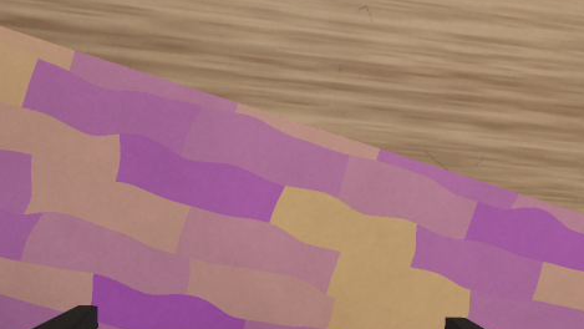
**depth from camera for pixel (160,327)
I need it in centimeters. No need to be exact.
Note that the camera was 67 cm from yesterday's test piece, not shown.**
roughly 20 cm

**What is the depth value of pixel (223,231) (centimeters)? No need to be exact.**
roughly 20 cm

